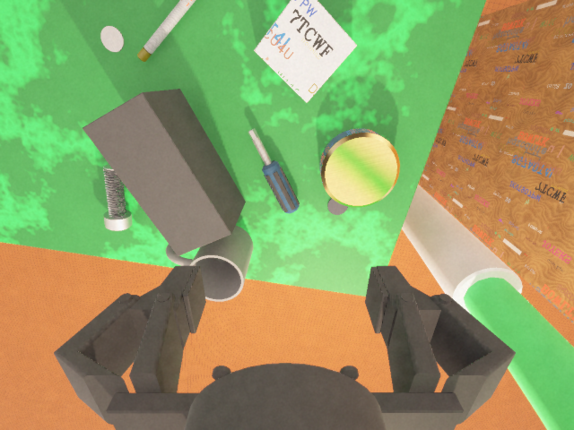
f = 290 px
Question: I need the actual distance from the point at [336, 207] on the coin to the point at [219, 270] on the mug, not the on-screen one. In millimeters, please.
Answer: 179

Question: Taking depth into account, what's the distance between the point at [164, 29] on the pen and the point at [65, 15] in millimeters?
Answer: 104

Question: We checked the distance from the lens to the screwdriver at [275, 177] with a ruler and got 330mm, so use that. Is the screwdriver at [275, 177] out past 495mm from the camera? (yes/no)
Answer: no

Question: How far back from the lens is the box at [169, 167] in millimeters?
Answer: 264

